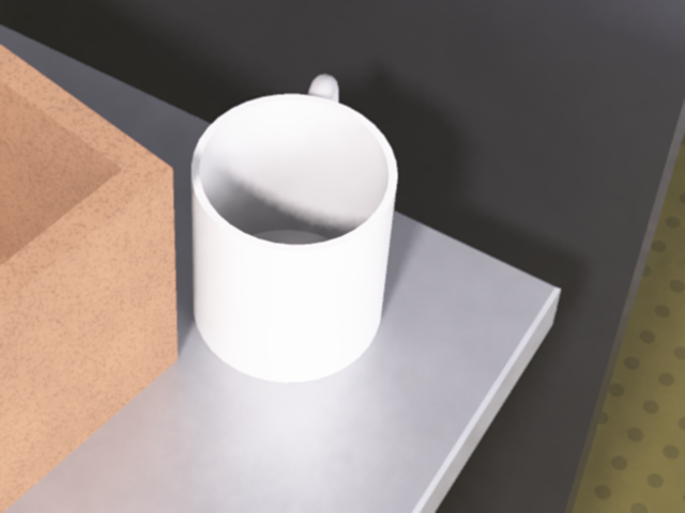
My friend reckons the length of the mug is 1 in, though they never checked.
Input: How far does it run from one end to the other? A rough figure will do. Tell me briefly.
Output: 5 in, roughly.
